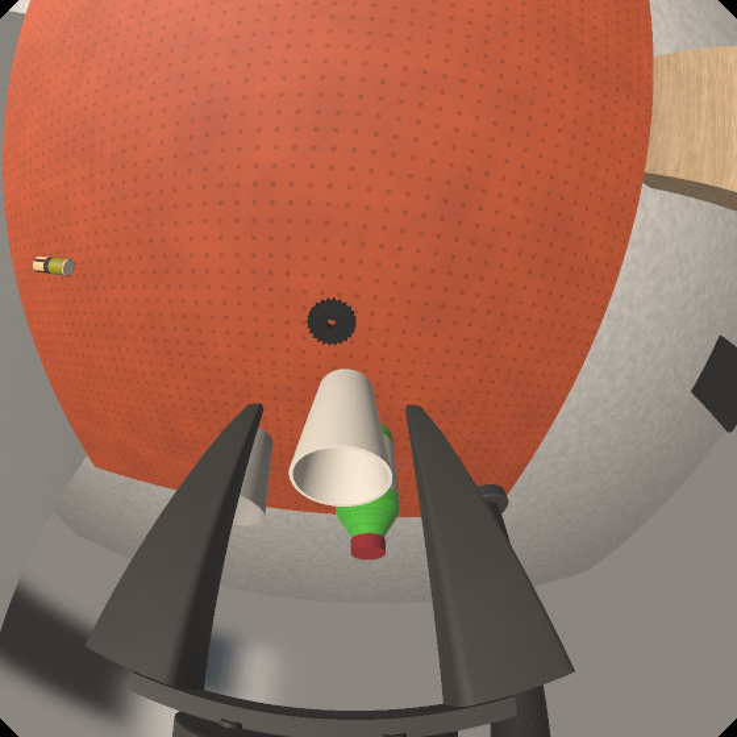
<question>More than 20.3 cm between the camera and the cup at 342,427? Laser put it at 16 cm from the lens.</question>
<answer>No</answer>
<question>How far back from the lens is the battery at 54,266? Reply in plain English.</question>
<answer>14.7 cm.</answer>
